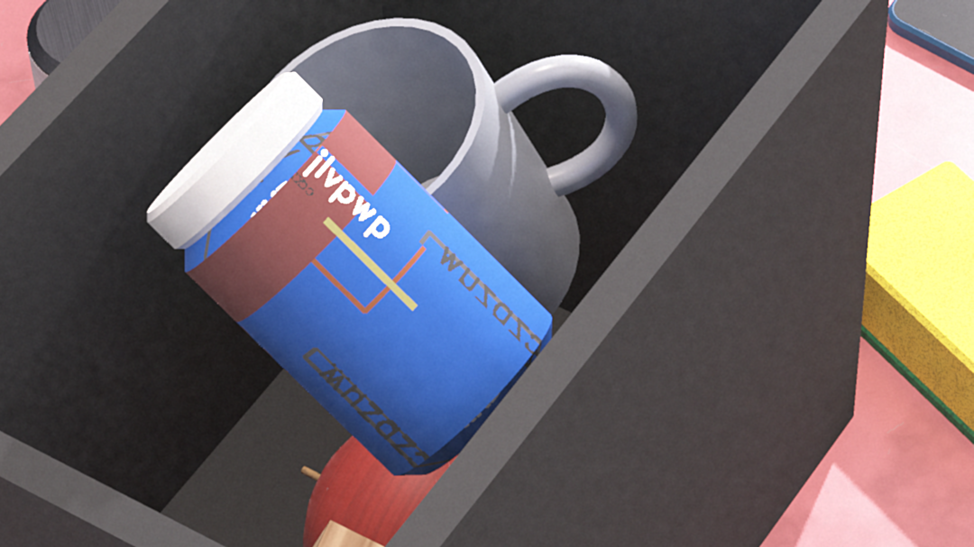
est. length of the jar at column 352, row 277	114 millimetres
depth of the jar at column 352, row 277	968 millimetres
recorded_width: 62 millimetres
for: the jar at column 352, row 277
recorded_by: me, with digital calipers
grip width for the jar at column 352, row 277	62 millimetres
